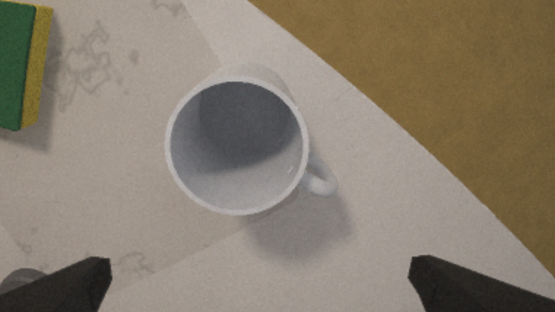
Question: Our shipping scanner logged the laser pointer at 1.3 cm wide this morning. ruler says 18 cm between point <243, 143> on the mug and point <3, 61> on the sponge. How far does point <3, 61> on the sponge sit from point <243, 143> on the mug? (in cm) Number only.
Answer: 18

